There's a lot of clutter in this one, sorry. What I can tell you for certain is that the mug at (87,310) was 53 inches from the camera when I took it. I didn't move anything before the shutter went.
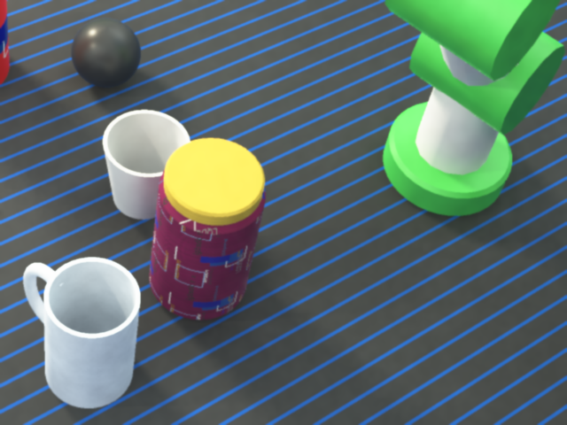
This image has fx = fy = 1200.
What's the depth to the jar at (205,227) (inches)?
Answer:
The distance between the lens and the jar at (205,227) is 50.3 inches.
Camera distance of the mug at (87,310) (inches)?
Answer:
The distance between the lens and the mug at (87,310) is 53 inches.
